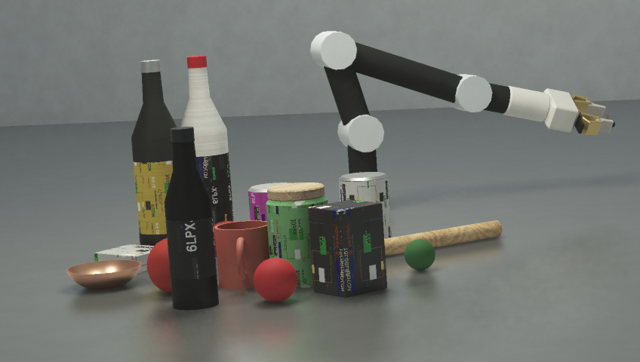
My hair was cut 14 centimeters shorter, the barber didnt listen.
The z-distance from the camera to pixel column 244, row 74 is 482 centimeters.
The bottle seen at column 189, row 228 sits 201 centimeters from the camera.
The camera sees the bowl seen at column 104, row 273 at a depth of 217 centimeters.
